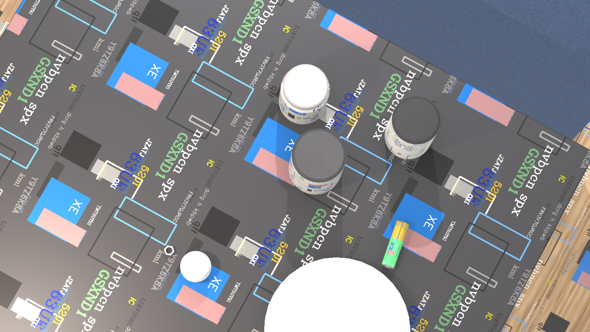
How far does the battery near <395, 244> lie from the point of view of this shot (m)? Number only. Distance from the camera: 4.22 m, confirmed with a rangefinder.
4.22

